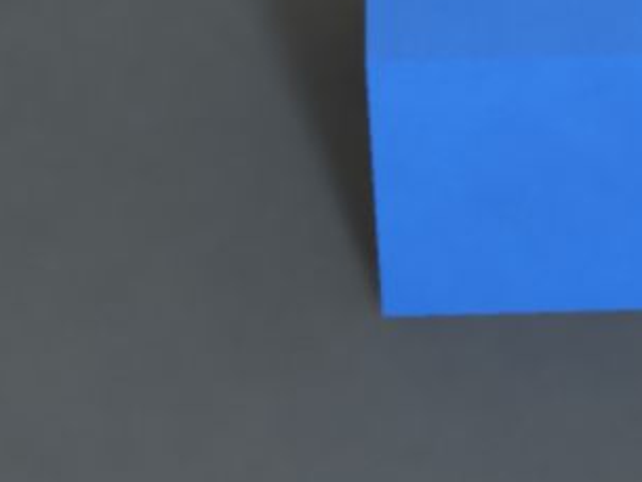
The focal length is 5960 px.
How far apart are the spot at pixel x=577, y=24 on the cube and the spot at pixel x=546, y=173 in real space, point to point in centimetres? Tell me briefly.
2 centimeters
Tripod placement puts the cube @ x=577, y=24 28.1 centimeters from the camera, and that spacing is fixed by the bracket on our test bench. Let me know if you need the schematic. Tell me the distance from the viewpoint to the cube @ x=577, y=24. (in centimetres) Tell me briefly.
28.1 centimeters, as you mentioned.
